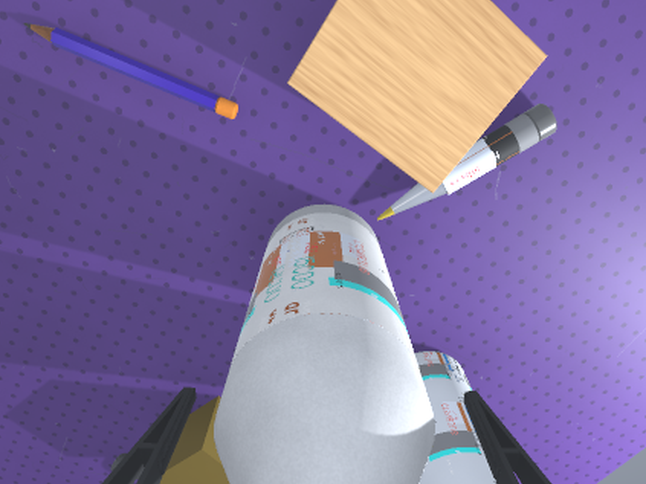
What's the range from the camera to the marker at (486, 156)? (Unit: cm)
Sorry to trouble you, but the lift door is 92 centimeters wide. 20 centimeters
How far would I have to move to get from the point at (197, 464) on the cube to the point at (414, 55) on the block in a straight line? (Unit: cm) 25 centimeters
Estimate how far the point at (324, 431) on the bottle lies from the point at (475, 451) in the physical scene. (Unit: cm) 13 centimeters
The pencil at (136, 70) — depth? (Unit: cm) 20 centimeters
